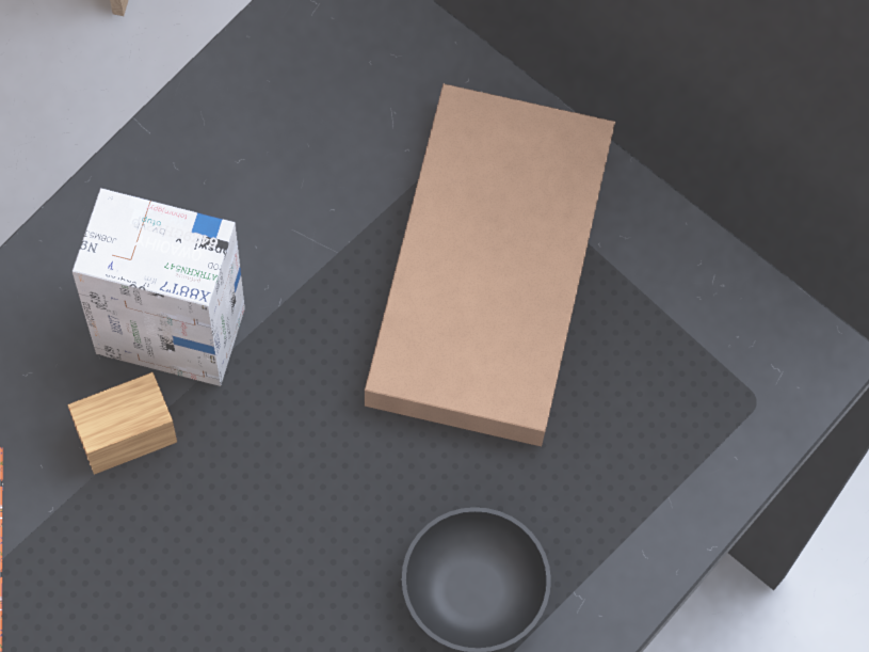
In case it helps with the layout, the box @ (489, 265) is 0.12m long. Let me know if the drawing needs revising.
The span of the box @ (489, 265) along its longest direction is 0.12m.
